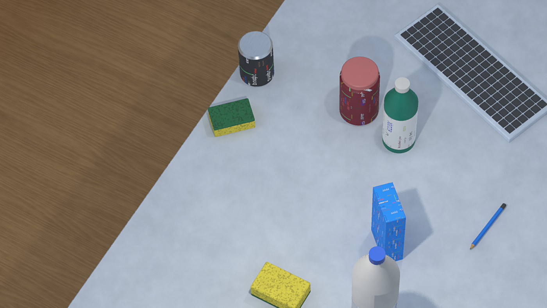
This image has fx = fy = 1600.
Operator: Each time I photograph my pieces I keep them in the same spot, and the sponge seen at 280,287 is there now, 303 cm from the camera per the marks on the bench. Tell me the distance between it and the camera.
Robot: 303 cm
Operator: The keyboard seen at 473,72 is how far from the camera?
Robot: 330 cm
